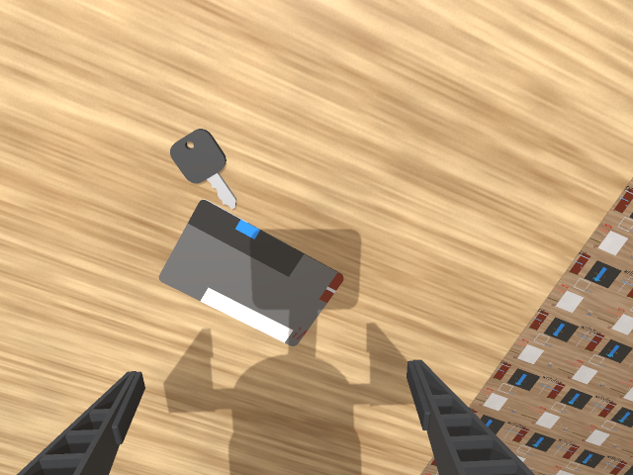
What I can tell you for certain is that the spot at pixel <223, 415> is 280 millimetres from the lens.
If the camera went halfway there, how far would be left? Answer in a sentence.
That would be 140 millimetres.
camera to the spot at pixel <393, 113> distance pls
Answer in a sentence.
It's 211 millimetres away.
